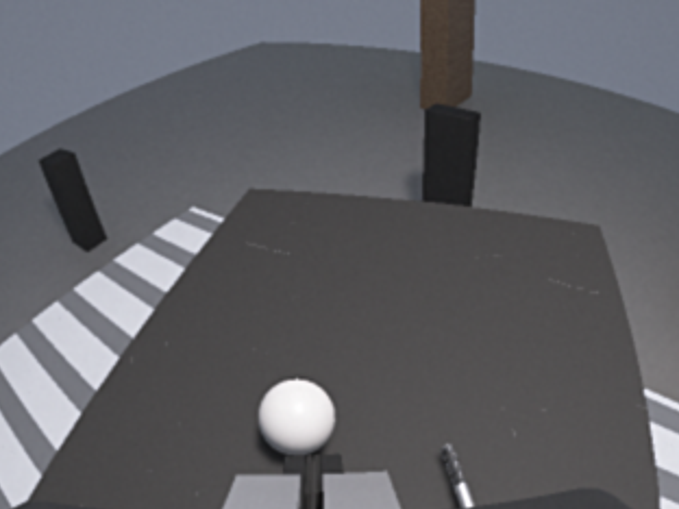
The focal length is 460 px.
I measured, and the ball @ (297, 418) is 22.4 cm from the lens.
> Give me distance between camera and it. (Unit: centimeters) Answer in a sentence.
The answer is 22.4 cm.
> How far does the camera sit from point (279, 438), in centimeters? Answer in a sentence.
It's 22.5 cm away.
